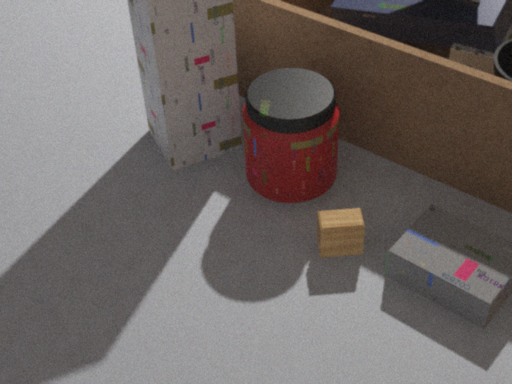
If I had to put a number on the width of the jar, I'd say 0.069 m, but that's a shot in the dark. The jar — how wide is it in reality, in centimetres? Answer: 7.9 centimetres
